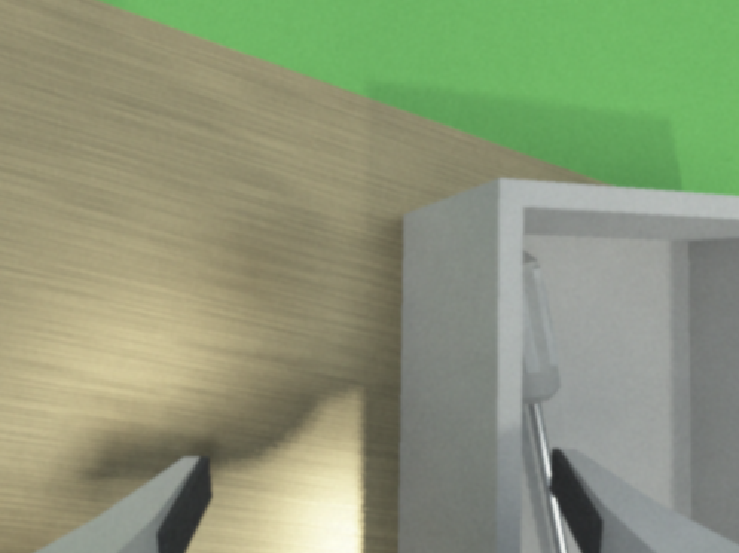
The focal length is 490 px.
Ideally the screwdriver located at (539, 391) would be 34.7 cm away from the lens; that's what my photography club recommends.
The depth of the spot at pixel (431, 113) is 14.7 cm.
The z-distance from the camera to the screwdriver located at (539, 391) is 13.2 cm.
